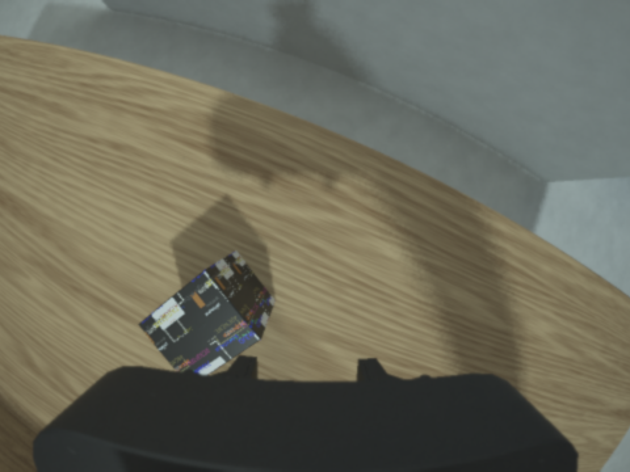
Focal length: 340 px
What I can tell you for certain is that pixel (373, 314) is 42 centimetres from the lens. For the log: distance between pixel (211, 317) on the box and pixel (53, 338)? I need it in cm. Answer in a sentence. I get 38 centimetres.
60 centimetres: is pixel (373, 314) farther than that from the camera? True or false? false
